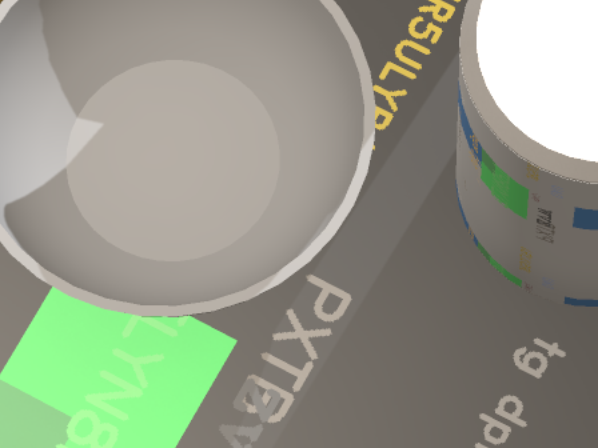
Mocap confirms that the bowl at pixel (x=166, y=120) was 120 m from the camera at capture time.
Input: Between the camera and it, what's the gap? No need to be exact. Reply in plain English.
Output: I think there's been a mix-up: it looks like 119 centimetres, not 120 m.
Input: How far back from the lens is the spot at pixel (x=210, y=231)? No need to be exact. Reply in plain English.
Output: I'd estimate 118 centimetres.
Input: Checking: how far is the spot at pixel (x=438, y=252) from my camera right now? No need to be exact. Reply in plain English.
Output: Looks like 118 centimetres.
